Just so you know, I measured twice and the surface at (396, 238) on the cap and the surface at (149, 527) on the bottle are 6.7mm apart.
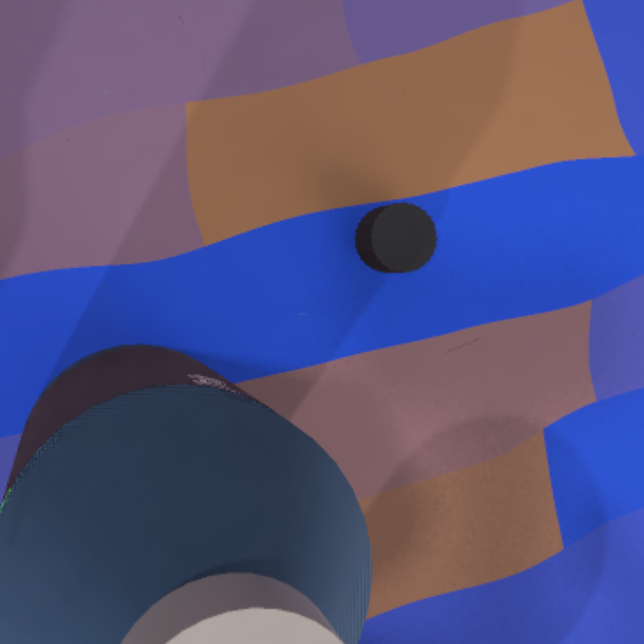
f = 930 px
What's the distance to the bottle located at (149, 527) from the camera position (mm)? 131mm.
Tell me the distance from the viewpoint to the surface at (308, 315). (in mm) 285mm.
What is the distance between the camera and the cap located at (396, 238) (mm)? 274mm.
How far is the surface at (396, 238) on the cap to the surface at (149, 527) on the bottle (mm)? 6.7mm can't be right. It looks like about 159mm.
